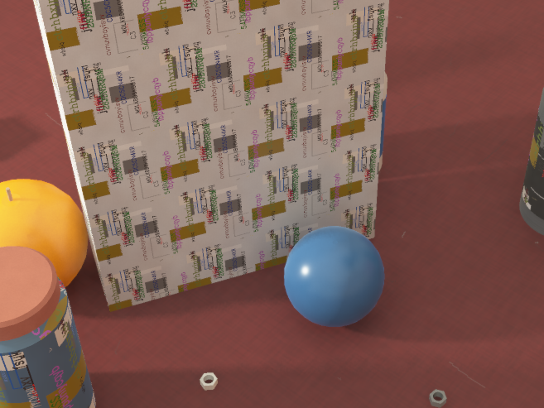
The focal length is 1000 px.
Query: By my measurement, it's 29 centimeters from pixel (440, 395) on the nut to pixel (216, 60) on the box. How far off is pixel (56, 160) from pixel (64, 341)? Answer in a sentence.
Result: The Euclidean distance from pixel (64, 341) to pixel (56, 160) measures 30.7 centimeters.
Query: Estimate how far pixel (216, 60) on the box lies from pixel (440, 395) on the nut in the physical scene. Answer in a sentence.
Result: In the real scene, pixel (440, 395) on the nut and pixel (216, 60) on the box are separated by 29 centimeters, point to point.
